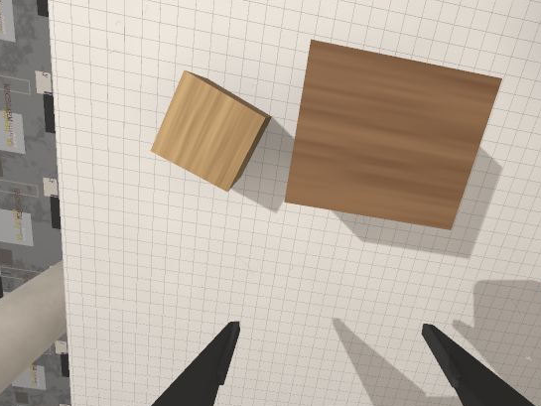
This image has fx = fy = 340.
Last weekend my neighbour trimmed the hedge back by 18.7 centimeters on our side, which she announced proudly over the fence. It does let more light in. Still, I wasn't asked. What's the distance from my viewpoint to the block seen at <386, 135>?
13.1 centimeters

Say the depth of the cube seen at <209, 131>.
18 centimeters

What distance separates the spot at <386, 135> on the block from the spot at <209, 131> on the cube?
9.1 centimeters

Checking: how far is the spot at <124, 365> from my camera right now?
27.8 centimeters

